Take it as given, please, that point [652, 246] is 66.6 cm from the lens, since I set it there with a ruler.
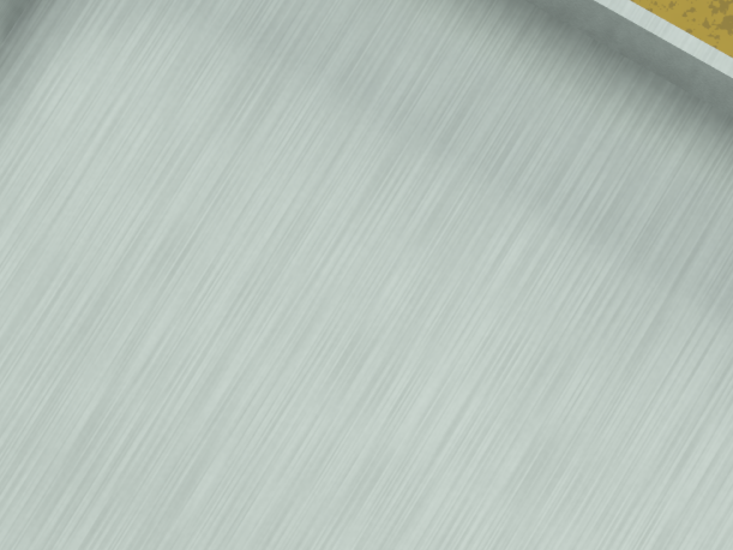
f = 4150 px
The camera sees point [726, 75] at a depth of 65.3 cm.
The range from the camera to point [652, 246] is 66.6 cm.
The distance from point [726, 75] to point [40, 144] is 11.1 cm.
